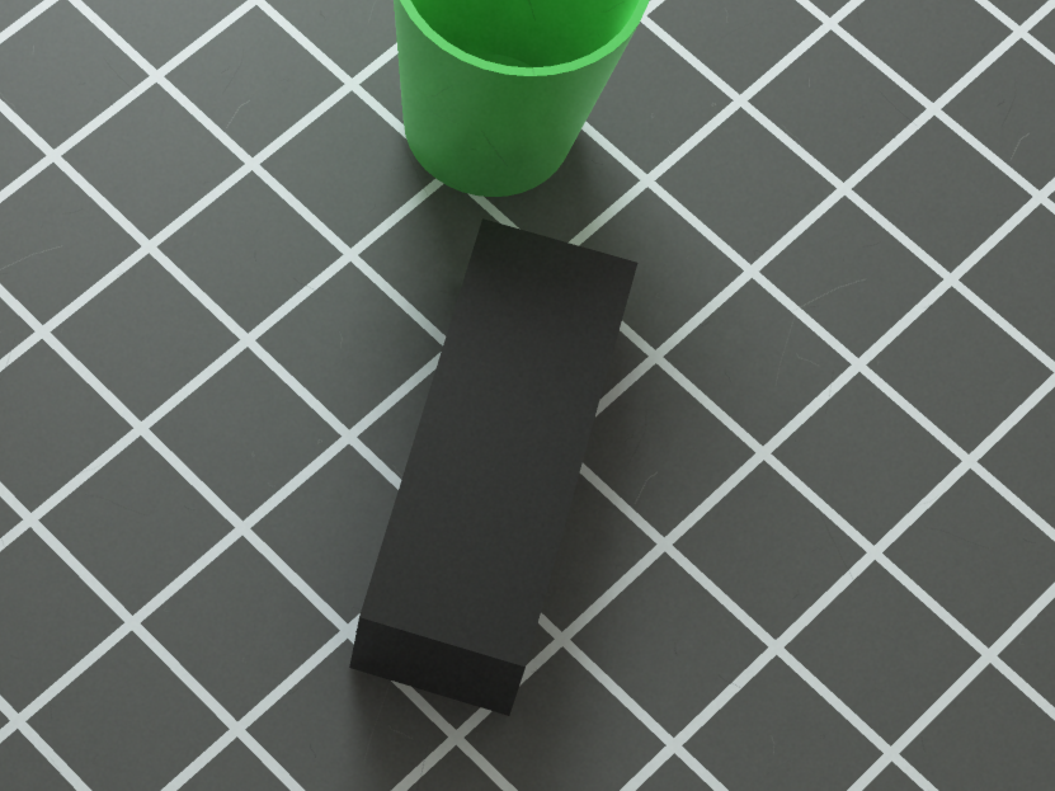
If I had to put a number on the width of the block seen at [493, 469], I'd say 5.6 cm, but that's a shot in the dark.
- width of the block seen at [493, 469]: 5 cm
